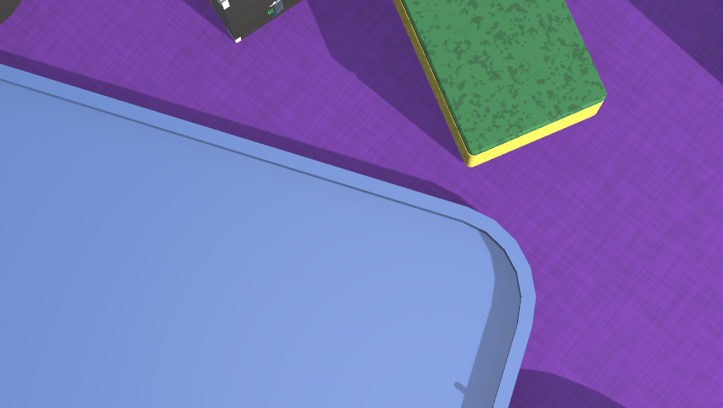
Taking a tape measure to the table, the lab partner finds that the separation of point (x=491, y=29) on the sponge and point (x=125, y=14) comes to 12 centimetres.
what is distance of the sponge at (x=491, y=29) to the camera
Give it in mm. 567 millimeters
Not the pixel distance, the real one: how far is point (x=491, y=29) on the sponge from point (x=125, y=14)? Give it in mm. 120 millimeters
